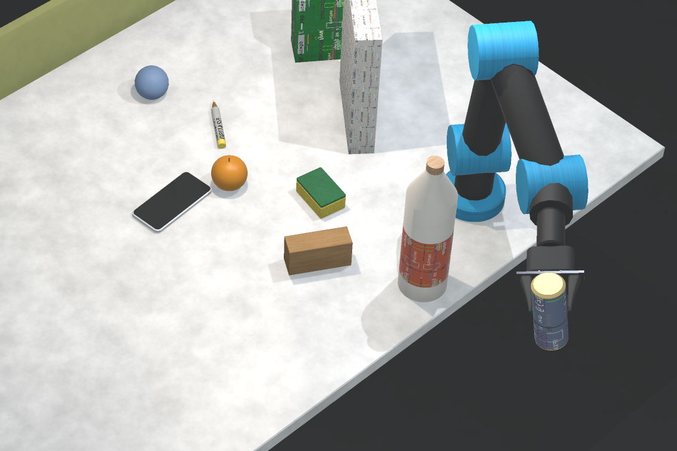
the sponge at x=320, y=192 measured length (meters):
0.09
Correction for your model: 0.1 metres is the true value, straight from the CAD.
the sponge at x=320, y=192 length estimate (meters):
0.1
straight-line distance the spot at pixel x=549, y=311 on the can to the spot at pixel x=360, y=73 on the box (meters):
0.77
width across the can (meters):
0.05
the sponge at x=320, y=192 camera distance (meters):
3.58
